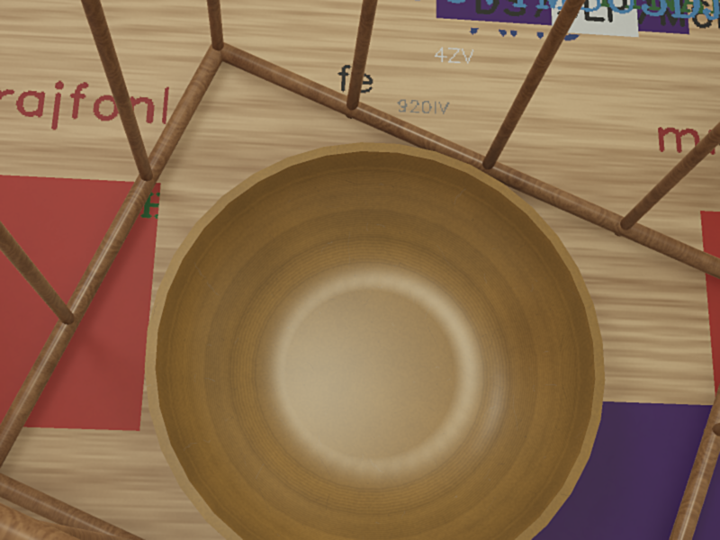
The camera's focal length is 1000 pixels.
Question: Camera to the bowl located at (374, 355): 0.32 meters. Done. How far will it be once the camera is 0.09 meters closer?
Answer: 0.23 meters.

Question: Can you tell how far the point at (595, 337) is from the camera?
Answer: Around 0.3 meters.

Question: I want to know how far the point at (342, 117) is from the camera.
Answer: Around 0.347 meters.

